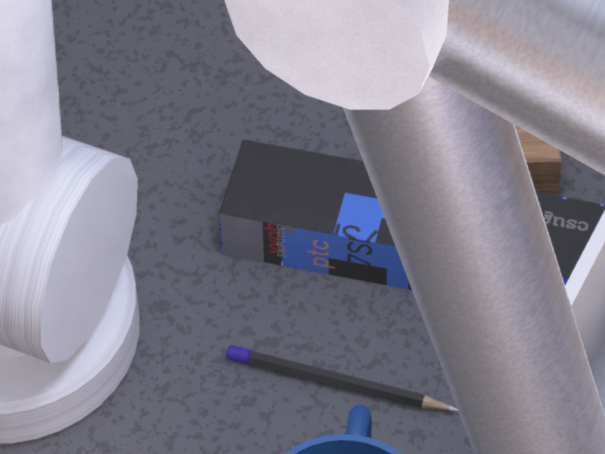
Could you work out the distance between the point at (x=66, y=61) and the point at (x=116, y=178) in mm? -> 213
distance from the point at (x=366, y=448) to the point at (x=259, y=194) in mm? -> 201
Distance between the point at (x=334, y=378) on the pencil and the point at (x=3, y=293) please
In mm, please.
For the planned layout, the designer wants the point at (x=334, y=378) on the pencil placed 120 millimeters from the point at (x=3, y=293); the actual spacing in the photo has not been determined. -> 189
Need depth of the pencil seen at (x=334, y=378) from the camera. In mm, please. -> 1219
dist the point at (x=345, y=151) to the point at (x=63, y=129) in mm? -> 153
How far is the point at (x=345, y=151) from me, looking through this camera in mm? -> 1312
